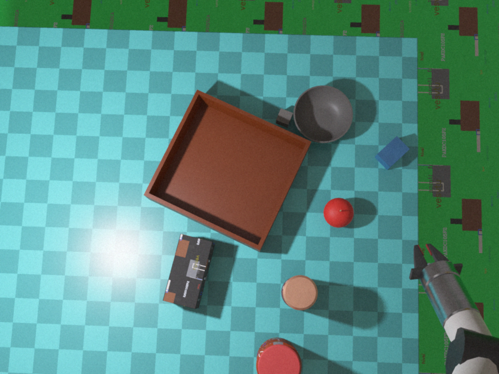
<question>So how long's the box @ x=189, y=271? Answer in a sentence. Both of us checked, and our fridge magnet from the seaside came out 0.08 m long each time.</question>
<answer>The overall length of the box @ x=189, y=271 works out to 0.14 m.</answer>
